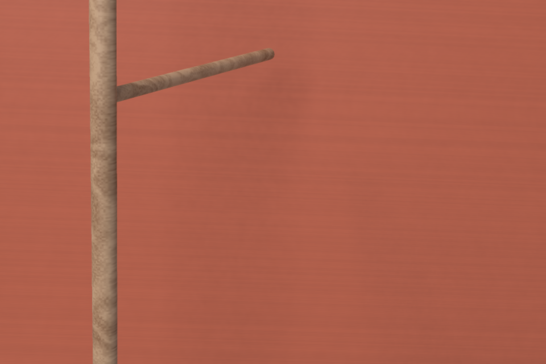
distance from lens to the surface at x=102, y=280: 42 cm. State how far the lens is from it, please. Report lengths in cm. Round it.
Depth: 42 cm.

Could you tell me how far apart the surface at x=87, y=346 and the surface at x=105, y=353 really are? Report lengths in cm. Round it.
I get 24 cm.

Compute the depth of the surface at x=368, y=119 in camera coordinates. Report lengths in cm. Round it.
It's 62 cm away.

